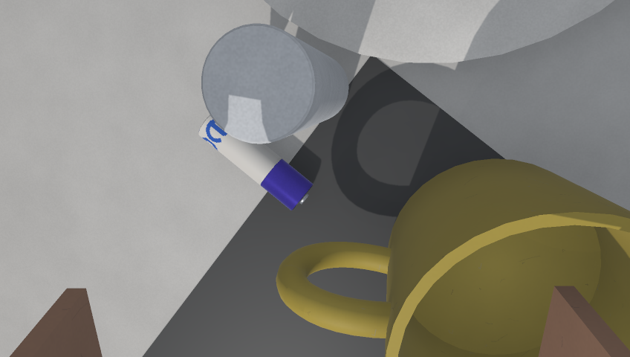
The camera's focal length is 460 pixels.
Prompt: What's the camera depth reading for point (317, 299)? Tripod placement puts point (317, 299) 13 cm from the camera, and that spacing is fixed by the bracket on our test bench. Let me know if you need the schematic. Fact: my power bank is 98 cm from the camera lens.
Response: 13 cm

